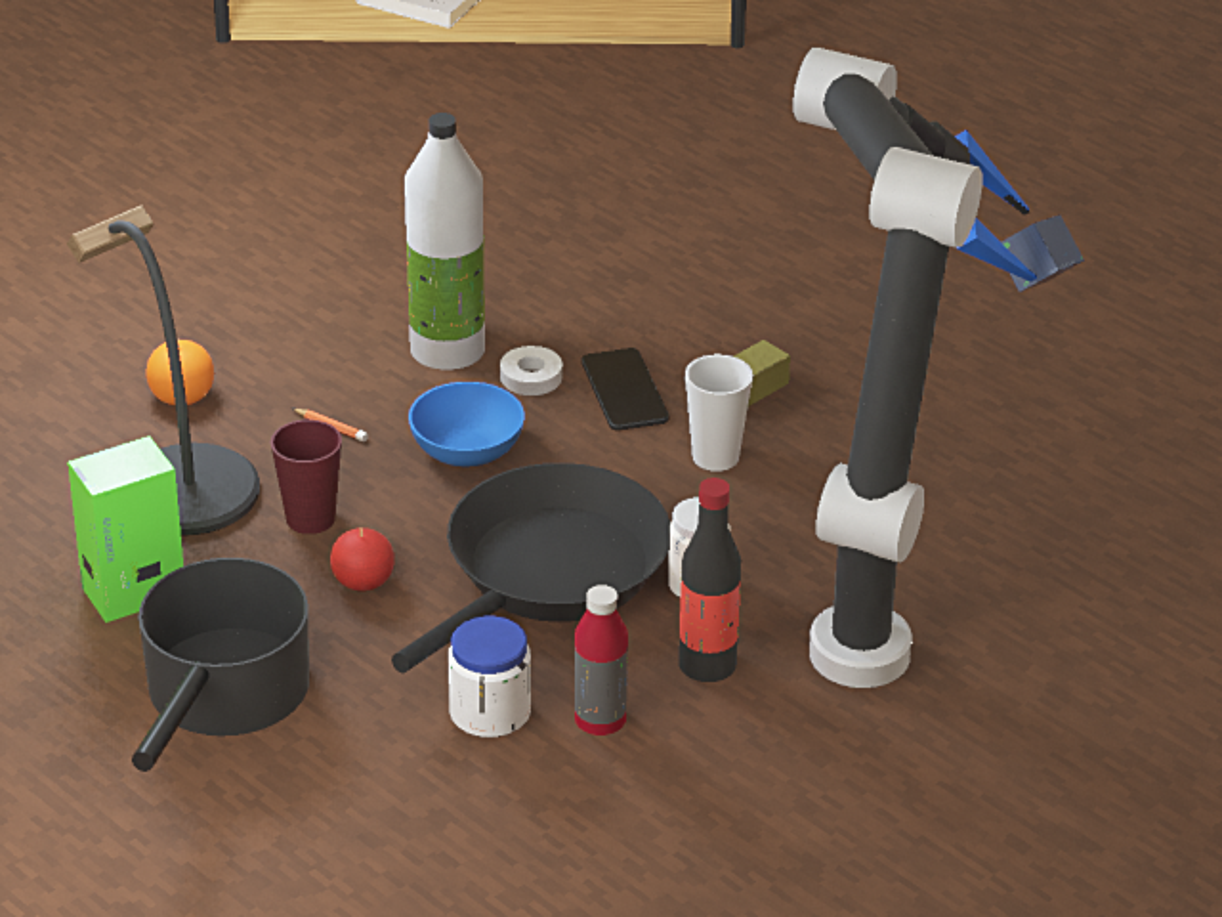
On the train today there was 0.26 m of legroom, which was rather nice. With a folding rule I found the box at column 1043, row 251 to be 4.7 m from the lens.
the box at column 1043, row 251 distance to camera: 4.7 m.
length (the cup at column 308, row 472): 0.16 m.
